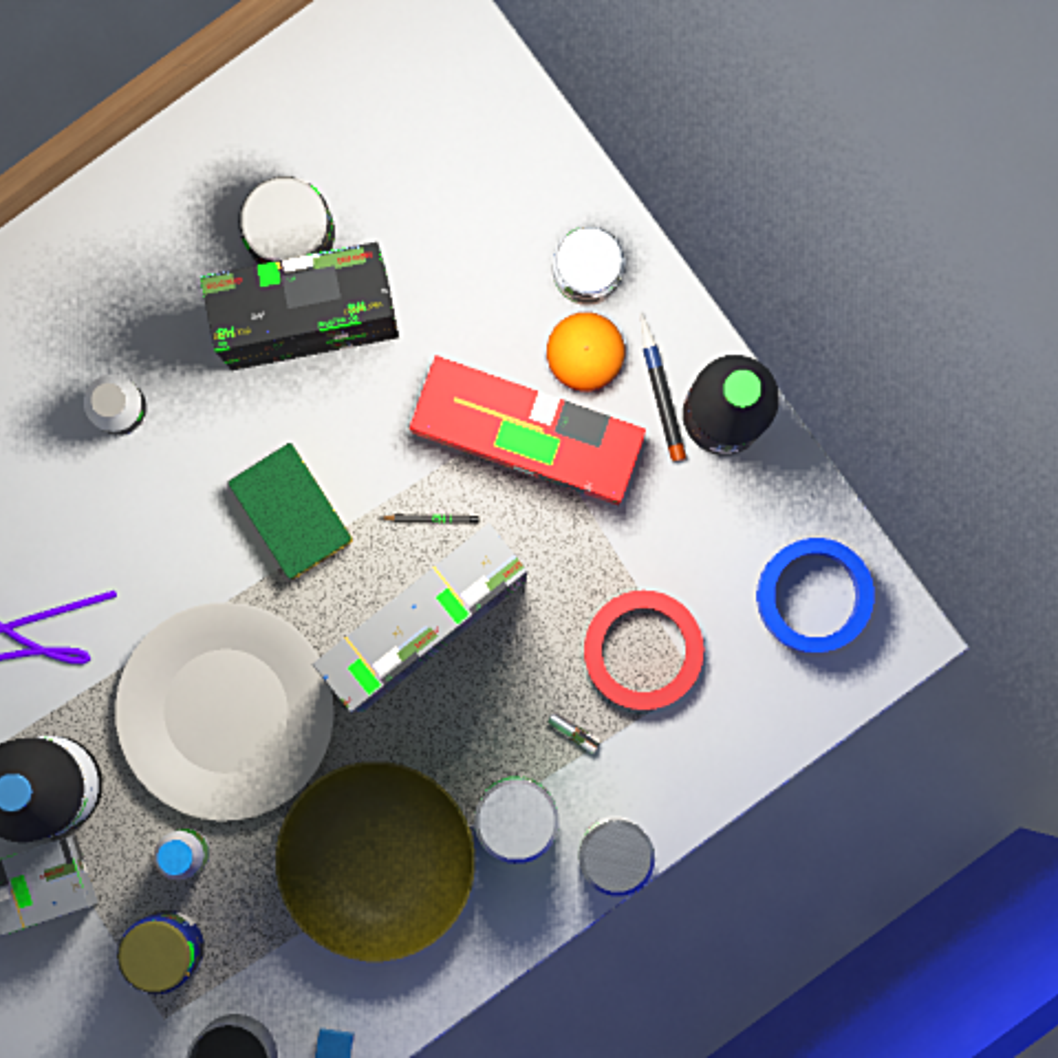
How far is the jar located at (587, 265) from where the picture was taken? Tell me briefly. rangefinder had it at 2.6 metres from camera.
According to the information above, 2.6 metres.

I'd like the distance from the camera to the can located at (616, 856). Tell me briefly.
Depth: 2.56 metres.

